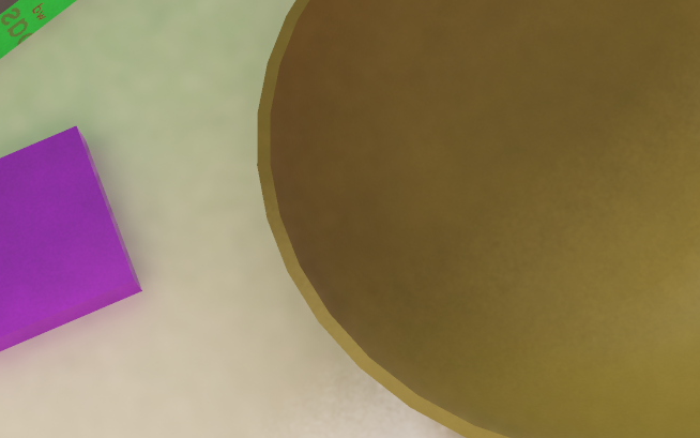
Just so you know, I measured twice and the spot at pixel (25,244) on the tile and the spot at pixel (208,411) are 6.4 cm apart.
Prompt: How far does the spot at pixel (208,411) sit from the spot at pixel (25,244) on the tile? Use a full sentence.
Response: Measured in 3D, the distance from the spot at pixel (25,244) on the tile to the spot at pixel (208,411) is 6.4 cm.

